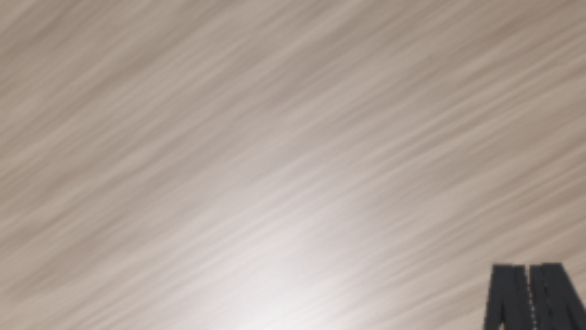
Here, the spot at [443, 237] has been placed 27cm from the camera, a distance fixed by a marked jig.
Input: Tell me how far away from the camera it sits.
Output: 27cm
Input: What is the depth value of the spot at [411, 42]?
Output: 22.5cm
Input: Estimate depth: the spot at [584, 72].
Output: 21.9cm
